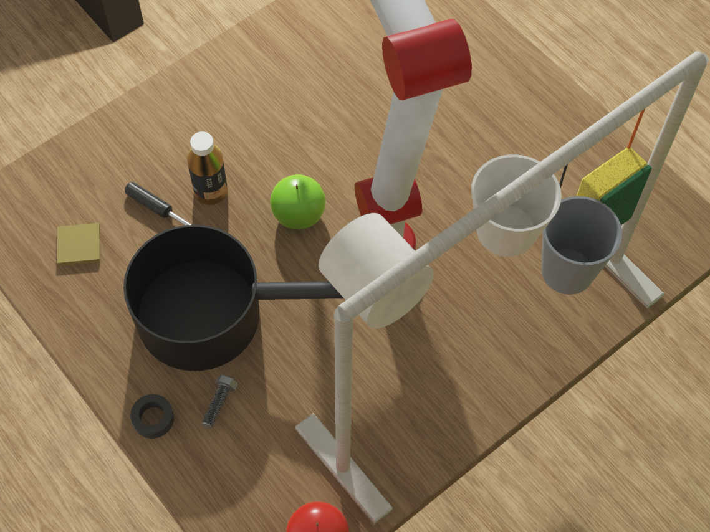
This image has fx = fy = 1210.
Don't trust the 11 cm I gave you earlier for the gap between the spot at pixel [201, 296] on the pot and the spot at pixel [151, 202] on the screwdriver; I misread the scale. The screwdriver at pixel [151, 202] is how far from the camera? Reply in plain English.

Looks like 168 cm.

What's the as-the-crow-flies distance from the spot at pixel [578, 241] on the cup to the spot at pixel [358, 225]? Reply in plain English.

I get 30.7 cm.

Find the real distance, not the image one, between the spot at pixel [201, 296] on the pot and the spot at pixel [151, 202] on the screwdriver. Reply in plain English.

I get 15.9 cm.

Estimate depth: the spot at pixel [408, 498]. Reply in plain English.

Approximately 150.7 cm.

